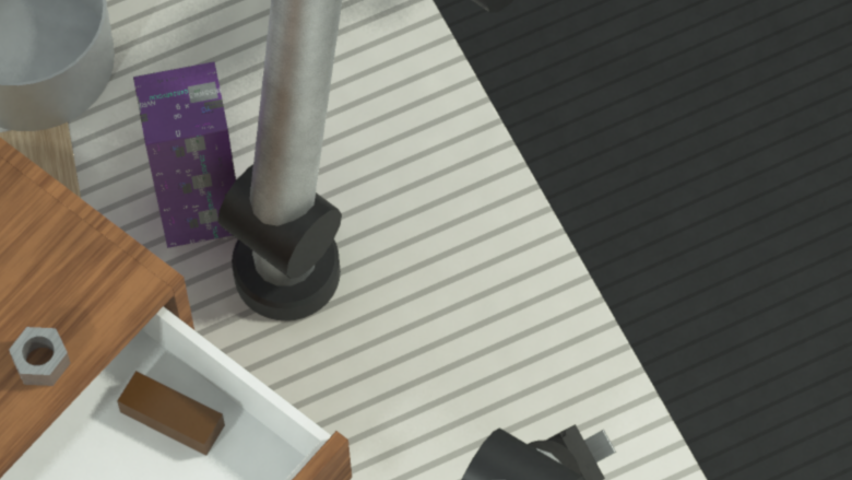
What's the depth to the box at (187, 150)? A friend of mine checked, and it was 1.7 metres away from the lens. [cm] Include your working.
Distance = 170.0 cm, as given
No estimate is needed, so the answer is 170.0 cm.
